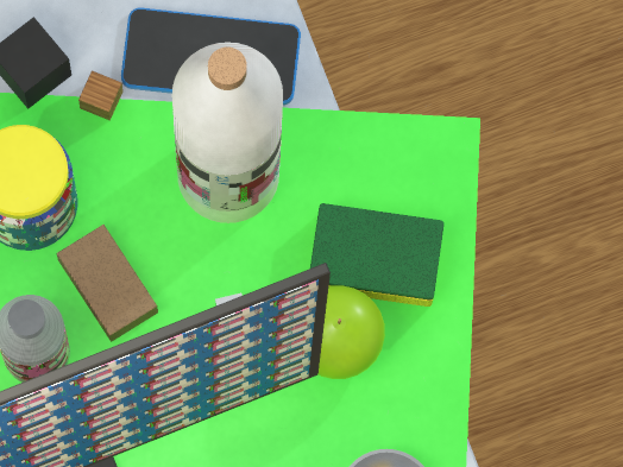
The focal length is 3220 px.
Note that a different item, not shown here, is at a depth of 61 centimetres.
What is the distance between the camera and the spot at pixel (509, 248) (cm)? 362 centimetres
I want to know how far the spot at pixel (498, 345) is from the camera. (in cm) 359 centimetres
